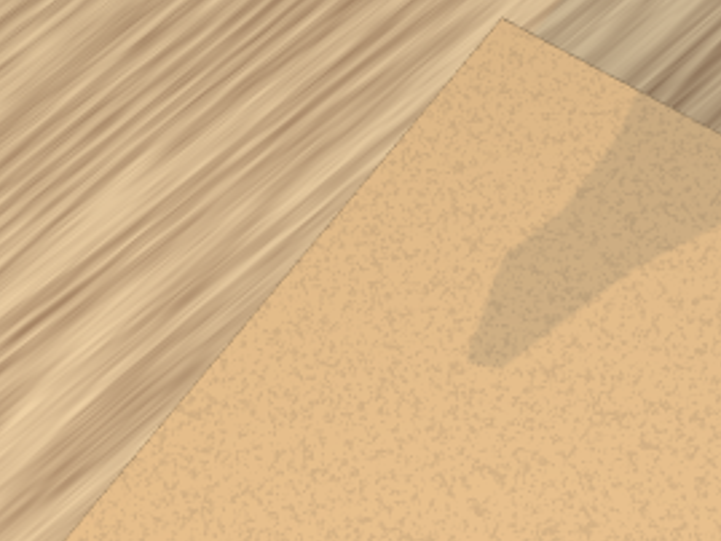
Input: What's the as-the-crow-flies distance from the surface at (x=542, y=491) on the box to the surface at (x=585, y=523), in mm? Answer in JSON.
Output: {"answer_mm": 9}
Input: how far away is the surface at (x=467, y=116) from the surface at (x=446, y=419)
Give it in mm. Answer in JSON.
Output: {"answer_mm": 62}
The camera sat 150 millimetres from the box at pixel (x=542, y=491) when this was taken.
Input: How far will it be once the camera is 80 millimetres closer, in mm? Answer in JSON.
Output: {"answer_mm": 70}
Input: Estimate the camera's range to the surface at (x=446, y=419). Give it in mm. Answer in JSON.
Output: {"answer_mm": 160}
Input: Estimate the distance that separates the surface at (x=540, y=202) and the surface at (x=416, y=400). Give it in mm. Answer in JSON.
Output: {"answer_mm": 44}
